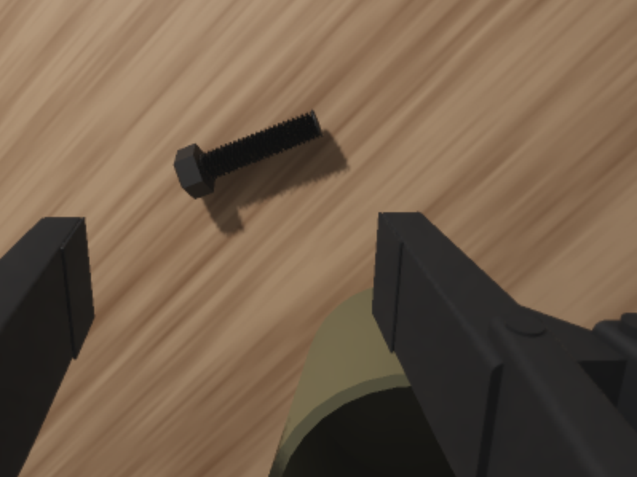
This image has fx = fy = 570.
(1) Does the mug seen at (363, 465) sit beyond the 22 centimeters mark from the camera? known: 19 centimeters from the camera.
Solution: No
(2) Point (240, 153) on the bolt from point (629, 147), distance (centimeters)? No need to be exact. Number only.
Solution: 11
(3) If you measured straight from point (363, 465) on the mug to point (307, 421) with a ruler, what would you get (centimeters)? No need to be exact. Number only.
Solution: 9
